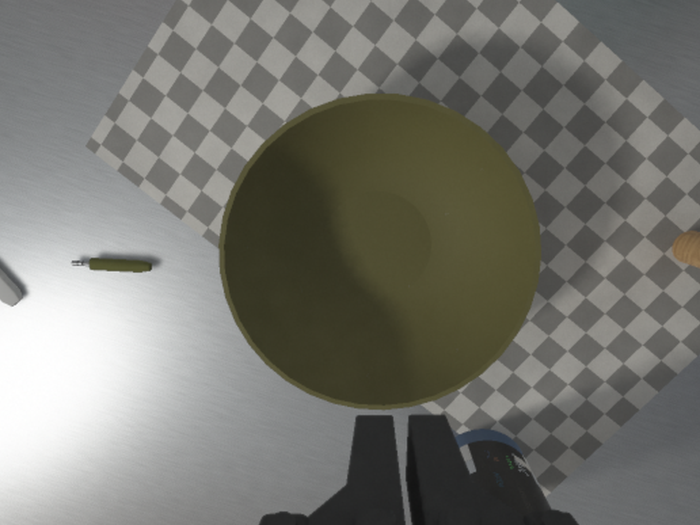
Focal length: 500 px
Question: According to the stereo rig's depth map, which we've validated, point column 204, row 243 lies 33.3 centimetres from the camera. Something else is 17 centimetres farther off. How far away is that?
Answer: 50.3 centimetres.

